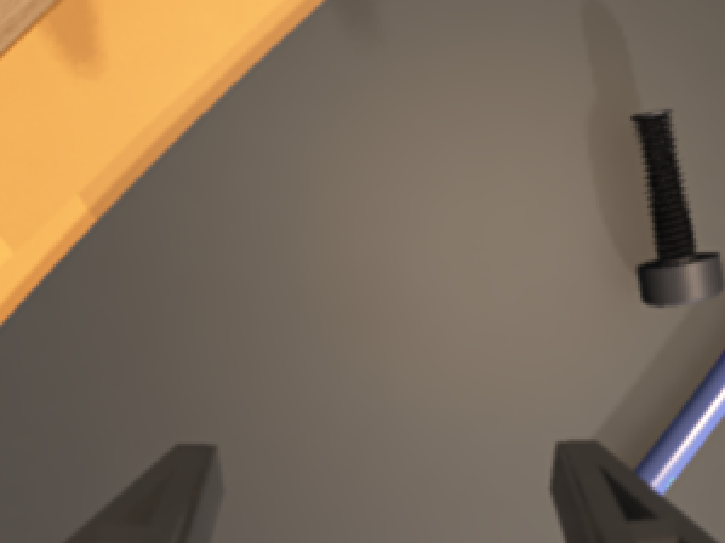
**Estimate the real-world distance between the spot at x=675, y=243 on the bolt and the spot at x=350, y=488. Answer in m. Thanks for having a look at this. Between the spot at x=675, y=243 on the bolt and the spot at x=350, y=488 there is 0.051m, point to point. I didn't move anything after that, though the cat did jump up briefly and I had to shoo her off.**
0.051m

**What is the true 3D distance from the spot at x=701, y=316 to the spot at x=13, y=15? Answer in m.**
0.685m

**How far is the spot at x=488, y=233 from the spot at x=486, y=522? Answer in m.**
0.038m

